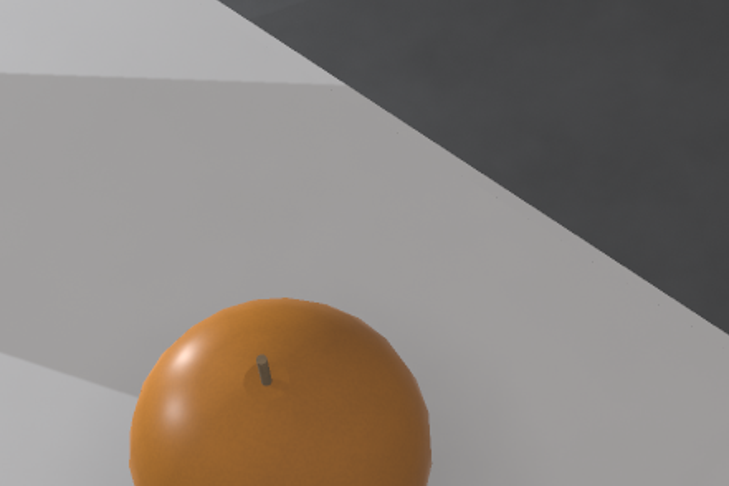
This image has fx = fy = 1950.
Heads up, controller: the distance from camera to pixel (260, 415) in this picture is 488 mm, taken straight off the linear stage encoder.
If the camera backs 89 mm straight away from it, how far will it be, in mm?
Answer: That comes to 577 mm.
